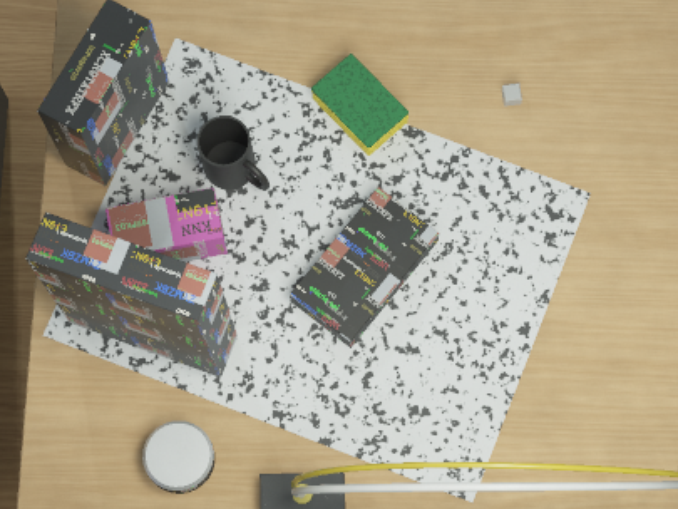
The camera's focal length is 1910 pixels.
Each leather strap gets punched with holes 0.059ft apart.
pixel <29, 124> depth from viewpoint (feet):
10.3
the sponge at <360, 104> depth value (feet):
7.9
